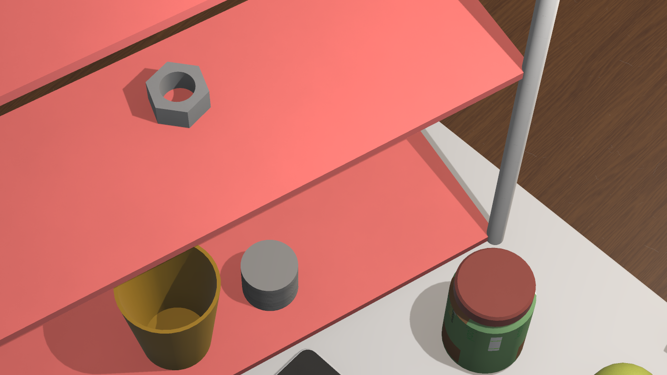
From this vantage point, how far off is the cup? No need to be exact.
127 cm

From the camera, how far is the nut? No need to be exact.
108 cm

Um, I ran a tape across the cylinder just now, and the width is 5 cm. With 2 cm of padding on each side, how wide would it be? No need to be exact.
9 cm

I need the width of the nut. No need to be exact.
4 cm

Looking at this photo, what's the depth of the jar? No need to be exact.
129 cm

